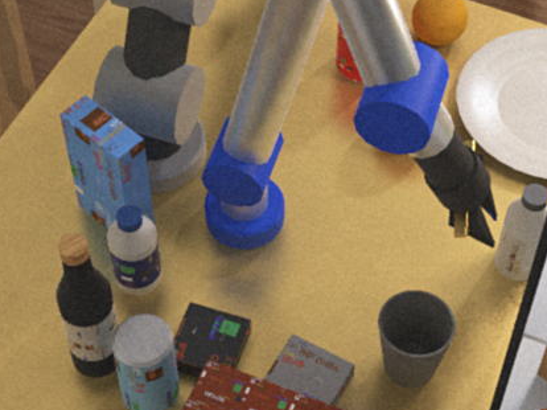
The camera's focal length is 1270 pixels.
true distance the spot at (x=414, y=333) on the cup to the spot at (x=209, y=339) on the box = 0.8 ft
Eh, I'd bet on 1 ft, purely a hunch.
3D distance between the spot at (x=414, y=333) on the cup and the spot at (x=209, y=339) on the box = 0.8 ft
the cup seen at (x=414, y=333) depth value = 4.9 ft
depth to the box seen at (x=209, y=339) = 4.8 ft
